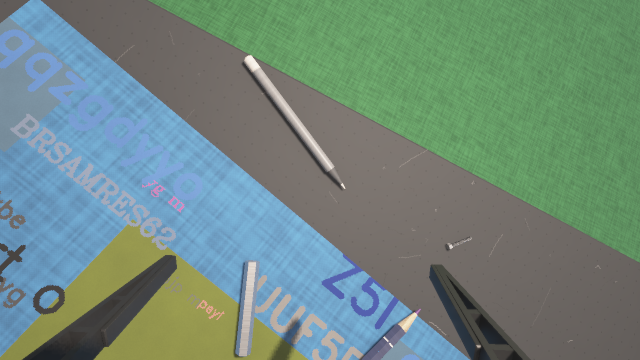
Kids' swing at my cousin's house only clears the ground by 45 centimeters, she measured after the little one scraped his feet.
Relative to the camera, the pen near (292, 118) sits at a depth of 24 centimeters.
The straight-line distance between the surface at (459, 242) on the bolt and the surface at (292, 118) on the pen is 16.2 centimeters.
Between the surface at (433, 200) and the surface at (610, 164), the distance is 135.6 centimeters.
